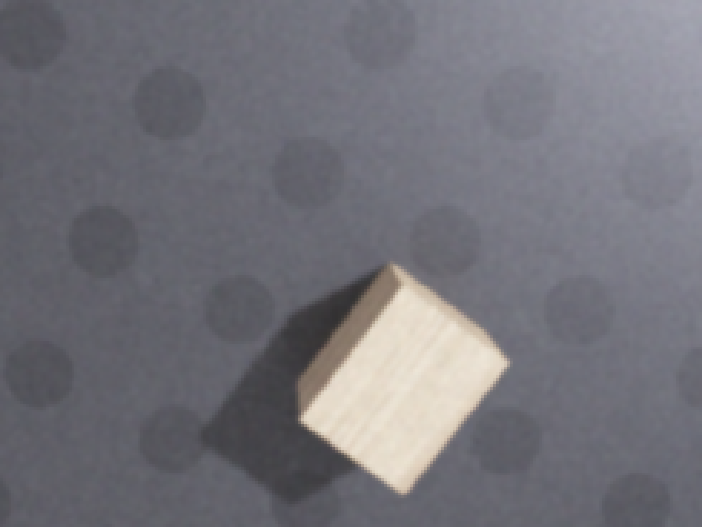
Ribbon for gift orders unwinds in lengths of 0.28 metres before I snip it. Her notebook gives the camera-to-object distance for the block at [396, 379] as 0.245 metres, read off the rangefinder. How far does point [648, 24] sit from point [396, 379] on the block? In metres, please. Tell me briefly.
Straight-line distance, point [396, 379] on the block to point [648, 24]: 0.084 metres.

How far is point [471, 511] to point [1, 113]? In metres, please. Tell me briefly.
Straight-line distance, point [471, 511] to point [1, 113]: 0.122 metres.

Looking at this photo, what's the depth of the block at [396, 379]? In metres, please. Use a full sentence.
Relative to the camera, the block at [396, 379] sits at a depth of 0.245 metres.

